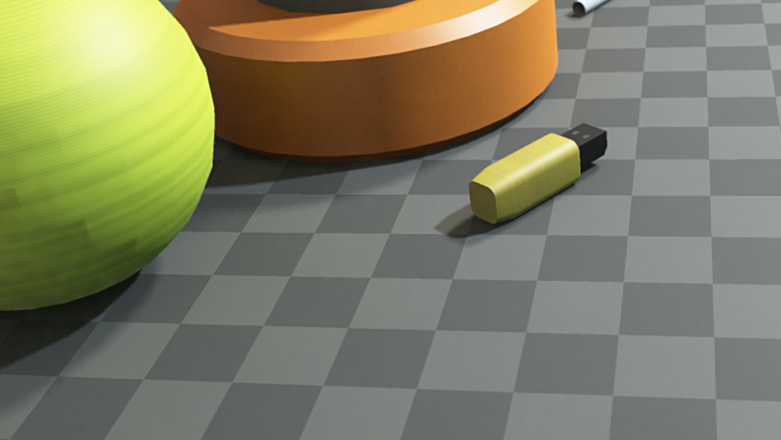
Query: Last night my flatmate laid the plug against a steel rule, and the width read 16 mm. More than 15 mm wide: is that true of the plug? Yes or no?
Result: yes
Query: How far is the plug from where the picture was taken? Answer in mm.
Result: 318 mm
